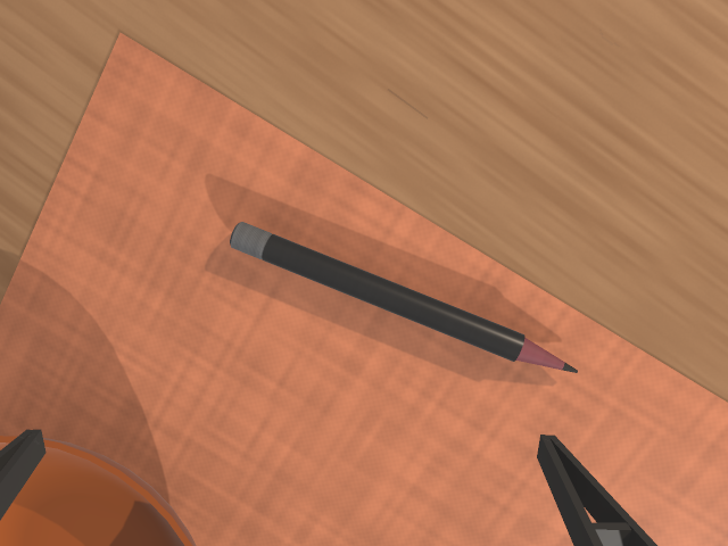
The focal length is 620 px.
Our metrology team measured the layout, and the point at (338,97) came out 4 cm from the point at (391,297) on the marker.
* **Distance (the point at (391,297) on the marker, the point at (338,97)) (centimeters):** 4
